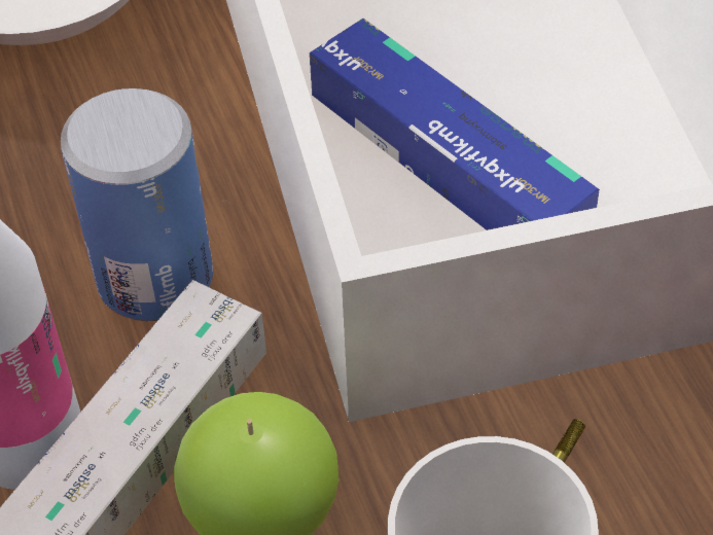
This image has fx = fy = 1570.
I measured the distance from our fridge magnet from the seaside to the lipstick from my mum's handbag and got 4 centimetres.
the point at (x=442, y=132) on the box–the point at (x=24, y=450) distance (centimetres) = 29.9
